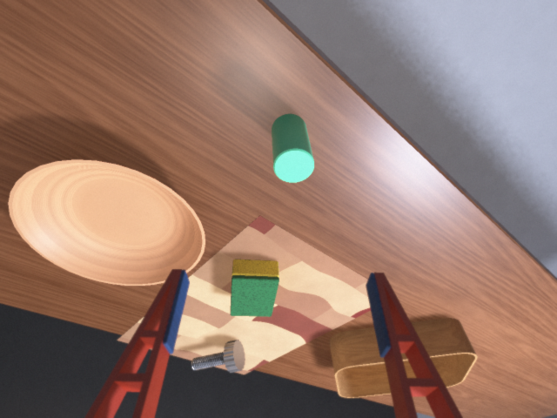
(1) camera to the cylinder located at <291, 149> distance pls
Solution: About 221 millimetres
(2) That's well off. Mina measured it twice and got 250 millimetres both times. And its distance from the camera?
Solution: 250 millimetres
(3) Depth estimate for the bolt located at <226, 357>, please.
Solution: About 569 millimetres
